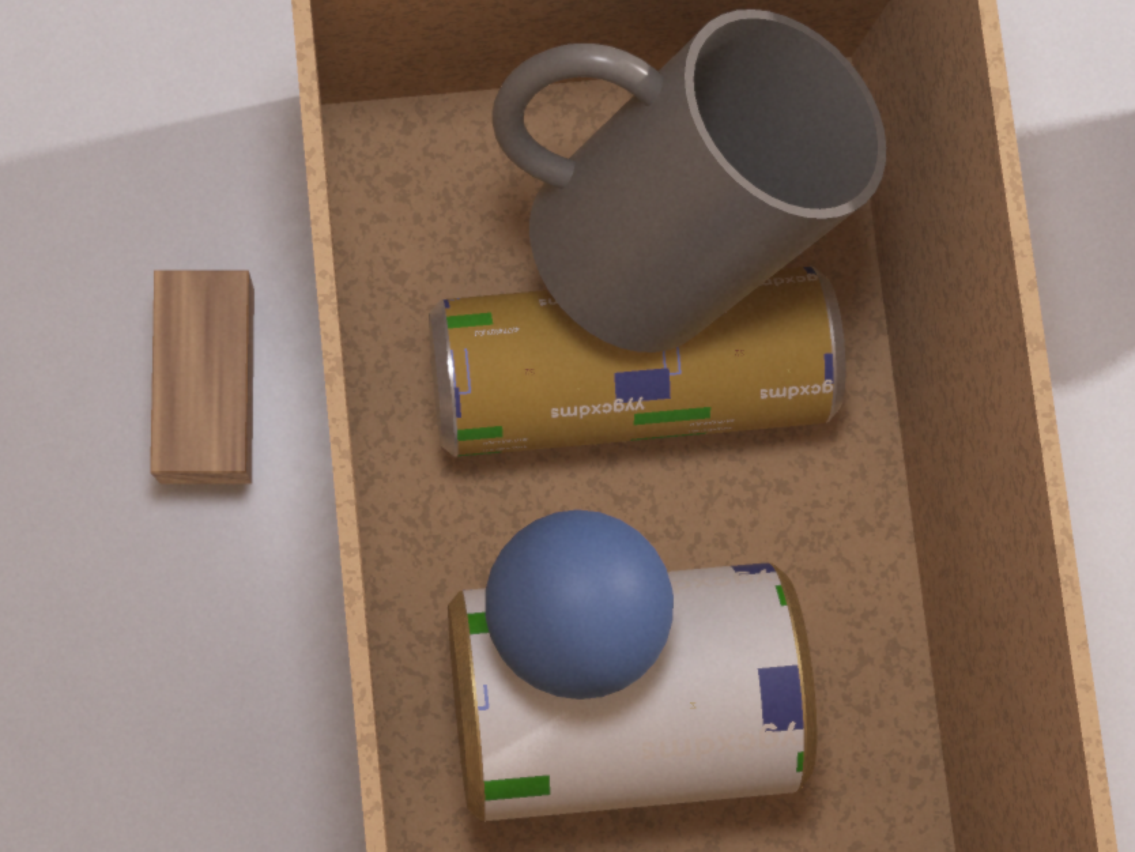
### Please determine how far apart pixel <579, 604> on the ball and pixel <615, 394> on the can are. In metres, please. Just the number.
0.107

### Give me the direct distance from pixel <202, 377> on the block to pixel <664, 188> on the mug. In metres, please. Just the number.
0.183

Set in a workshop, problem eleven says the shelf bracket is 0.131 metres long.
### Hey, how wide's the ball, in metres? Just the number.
0.055

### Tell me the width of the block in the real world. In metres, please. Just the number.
0.033

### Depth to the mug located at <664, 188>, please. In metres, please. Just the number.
0.698

